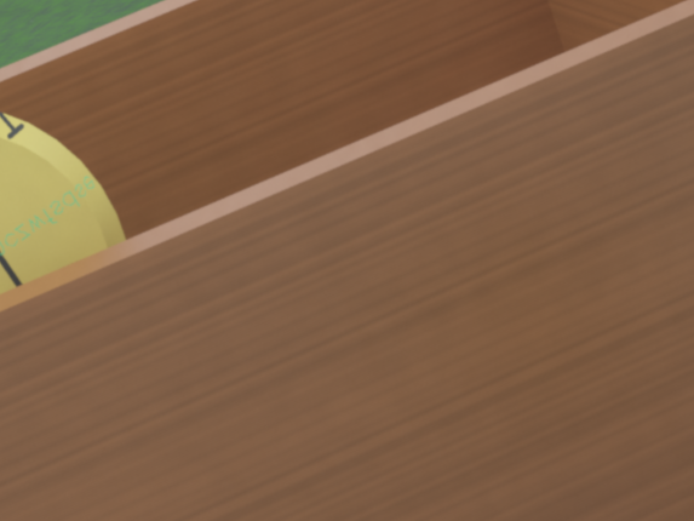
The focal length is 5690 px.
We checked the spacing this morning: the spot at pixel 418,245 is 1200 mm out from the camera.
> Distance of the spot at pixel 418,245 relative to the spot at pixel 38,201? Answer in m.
0.08
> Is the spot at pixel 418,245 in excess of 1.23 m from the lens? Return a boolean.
False
